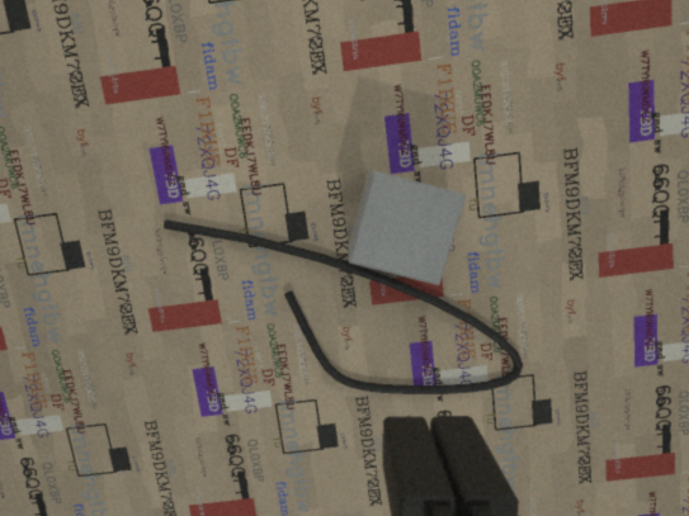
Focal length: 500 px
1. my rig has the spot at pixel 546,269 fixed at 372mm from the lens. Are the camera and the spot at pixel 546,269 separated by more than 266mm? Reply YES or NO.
YES
